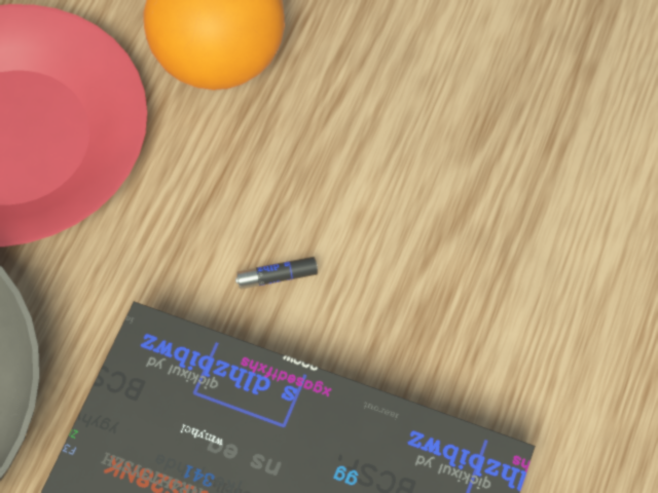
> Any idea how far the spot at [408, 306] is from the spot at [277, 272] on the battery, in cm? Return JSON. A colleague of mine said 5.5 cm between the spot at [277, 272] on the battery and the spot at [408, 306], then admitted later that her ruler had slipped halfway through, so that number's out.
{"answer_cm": 7.5}
